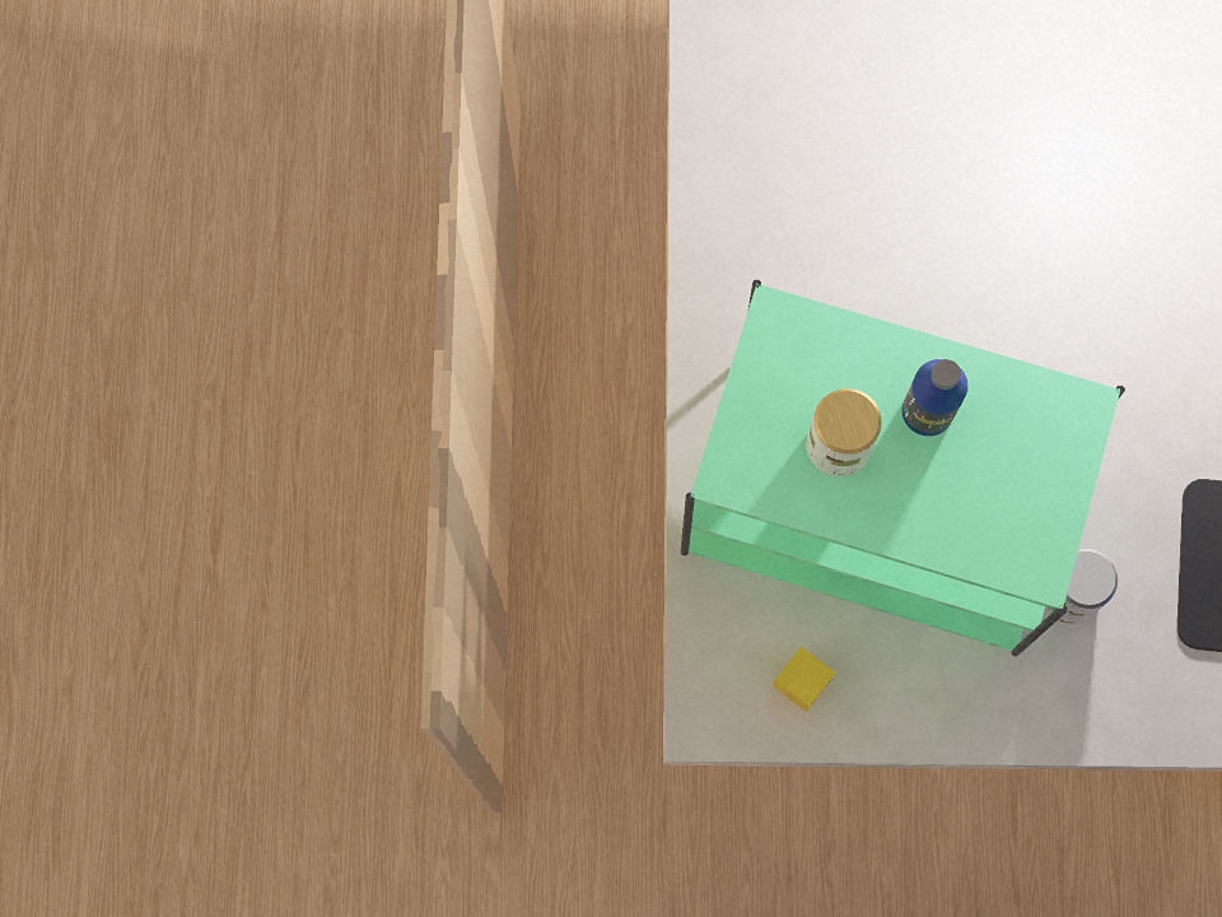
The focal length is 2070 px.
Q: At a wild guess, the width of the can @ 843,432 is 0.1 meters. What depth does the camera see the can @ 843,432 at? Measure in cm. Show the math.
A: Real size ≈ 7.0 cm
Edges: (813, 422), (874, 443)
Size in the image = √((874 − 813)² + (443 − 422)²) = 65 px
Distance = focal length × real size / size in the image = 2070 × 7.0 / 65 = 222.9 cm
